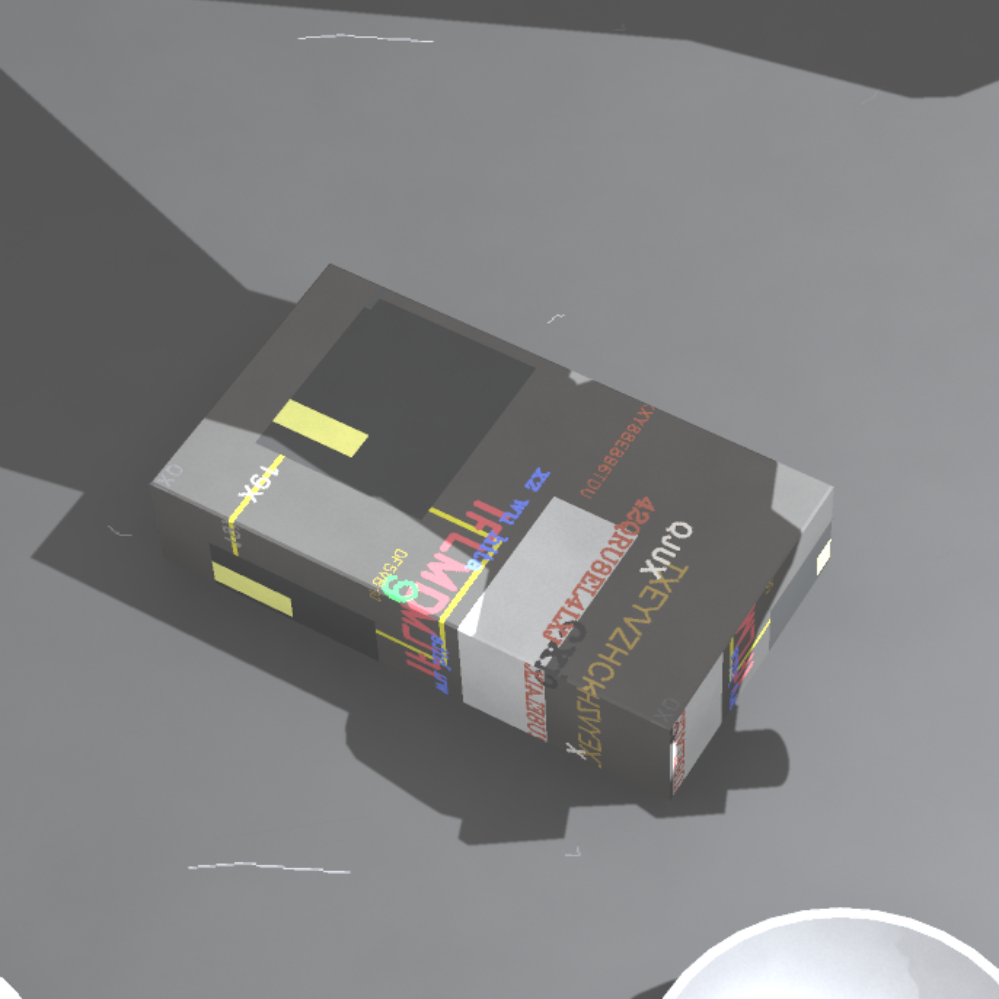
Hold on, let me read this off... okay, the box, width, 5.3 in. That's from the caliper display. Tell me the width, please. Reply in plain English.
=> 5.3 in wide.
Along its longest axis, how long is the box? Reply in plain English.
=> It's 9.1 in long.
